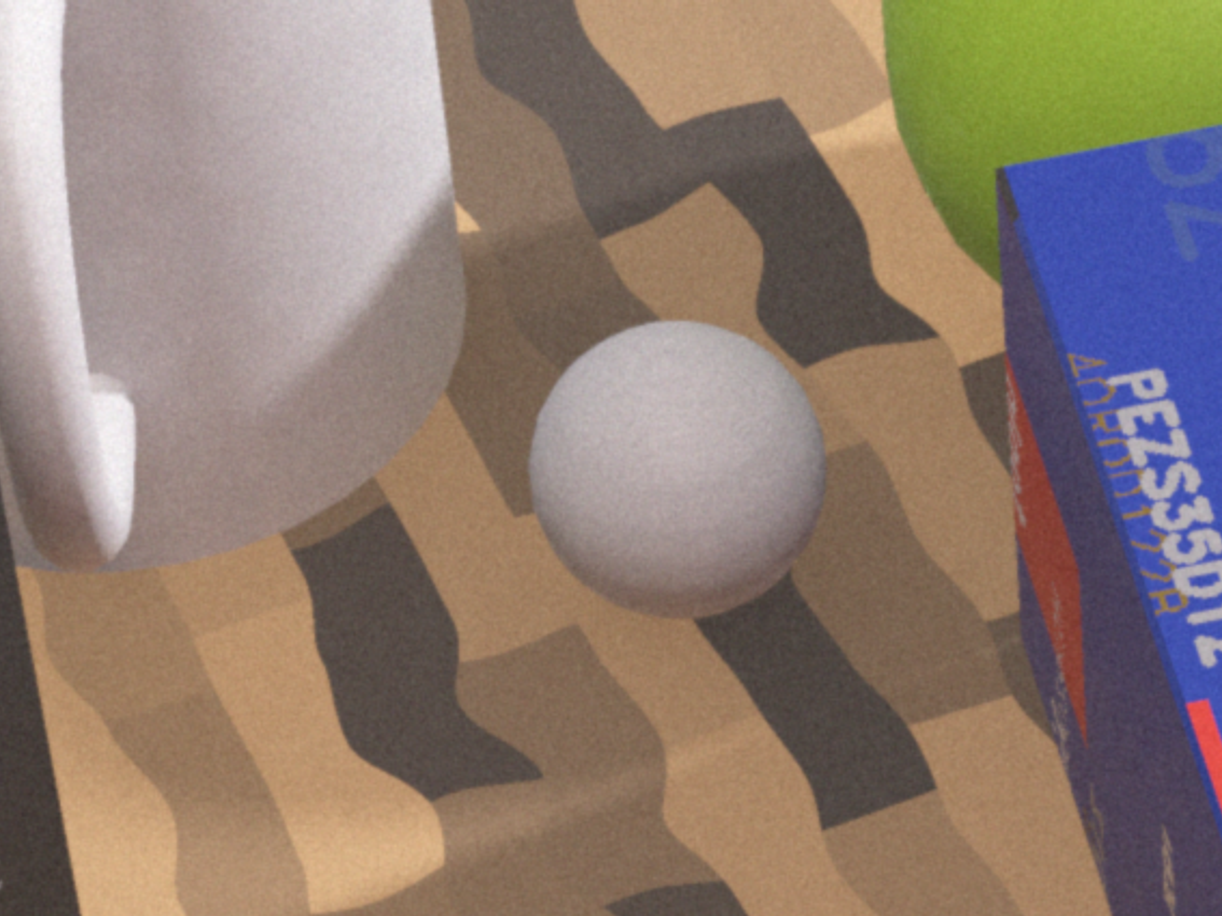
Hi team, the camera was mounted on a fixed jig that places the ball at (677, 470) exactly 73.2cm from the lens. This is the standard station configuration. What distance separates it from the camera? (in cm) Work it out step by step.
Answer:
Distance = 73.2 cm (given)
So the depth is 73.2 cm.
